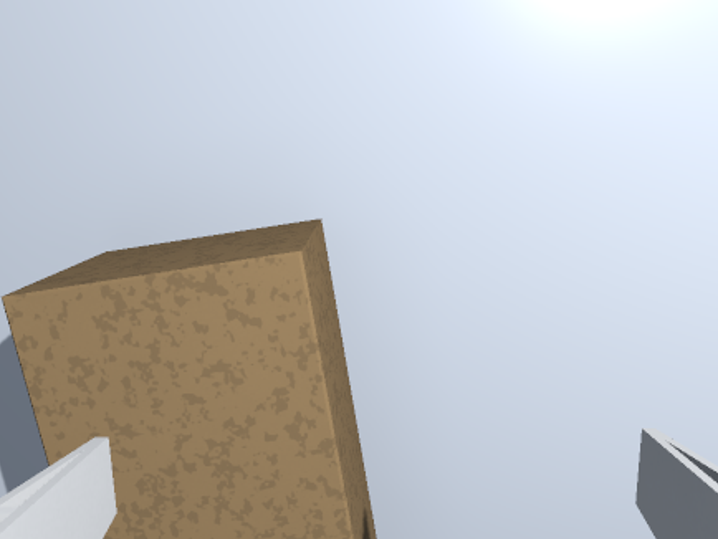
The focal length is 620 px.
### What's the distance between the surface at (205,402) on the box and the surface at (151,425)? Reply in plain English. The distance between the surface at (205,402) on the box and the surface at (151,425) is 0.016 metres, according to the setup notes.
Measured point to point, the surface at (205,402) on the box and the surface at (151,425) are 0.016 metres apart.

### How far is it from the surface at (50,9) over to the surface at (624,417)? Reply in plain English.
As the crow flies, the surface at (50,9) to the surface at (624,417) is 0.249 metres.

